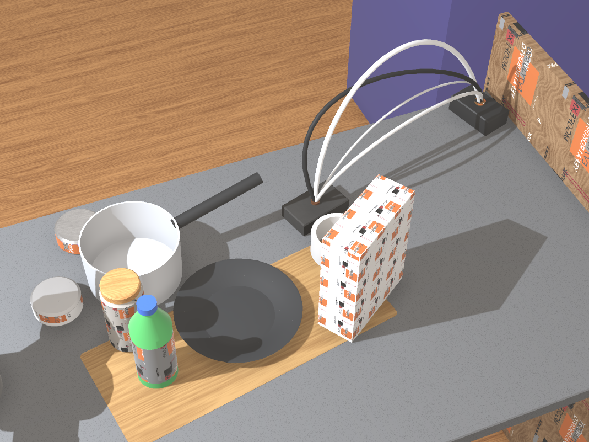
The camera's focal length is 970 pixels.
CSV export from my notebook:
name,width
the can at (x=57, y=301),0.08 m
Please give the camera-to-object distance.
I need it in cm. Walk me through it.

Actual span = 8.0 cm (your figure)
Edge pixels: (32, 307), (81, 295)
Span in pixels = √((81 − 32)² + (307 − 295)²) = 50 px
Depth = focal length × actual span / span in pixels = 970 × 8.0 / 50 = 155.2 cm
